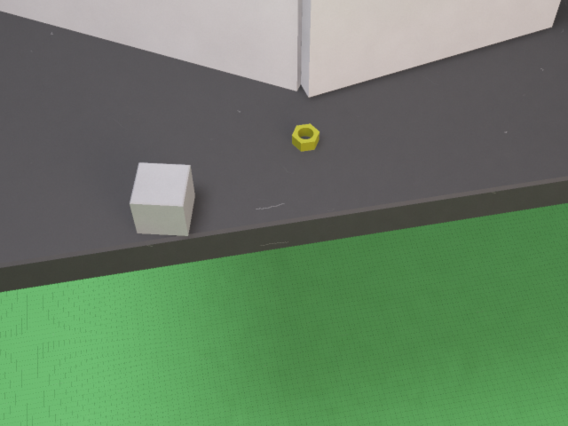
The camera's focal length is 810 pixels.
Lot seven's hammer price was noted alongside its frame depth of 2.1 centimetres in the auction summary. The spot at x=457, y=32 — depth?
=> About 57.2 centimetres from the camera.
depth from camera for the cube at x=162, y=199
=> Close to 47.5 centimetres.
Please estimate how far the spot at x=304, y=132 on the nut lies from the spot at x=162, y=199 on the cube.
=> That's roughly 11.9 centimetres.
